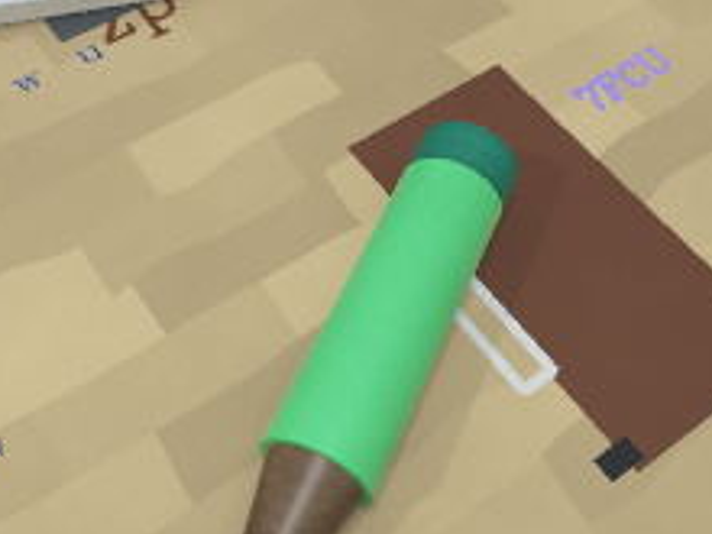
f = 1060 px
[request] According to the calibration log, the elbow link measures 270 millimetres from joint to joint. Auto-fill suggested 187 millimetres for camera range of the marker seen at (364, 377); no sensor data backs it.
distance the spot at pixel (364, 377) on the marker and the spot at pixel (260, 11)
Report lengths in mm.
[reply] 89 millimetres
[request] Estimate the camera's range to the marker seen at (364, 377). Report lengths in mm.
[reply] 148 millimetres
